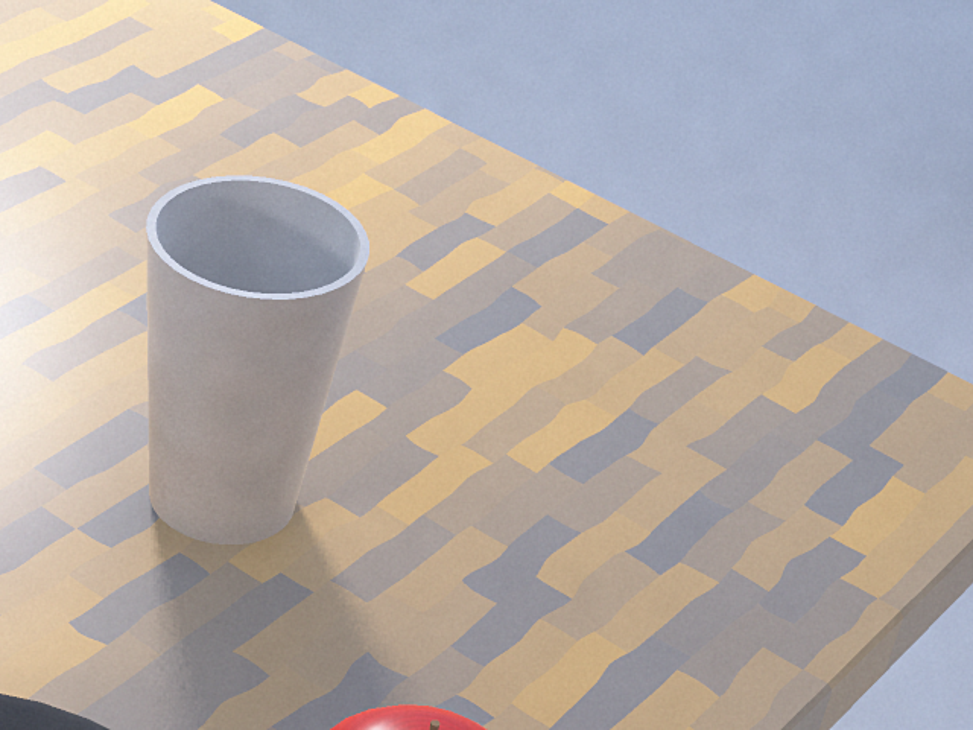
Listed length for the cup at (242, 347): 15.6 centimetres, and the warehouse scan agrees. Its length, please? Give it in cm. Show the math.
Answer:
Physical size ≈ 15.6 cm (your figure)
No estimate is needed, so the answer is 15.6 cm.
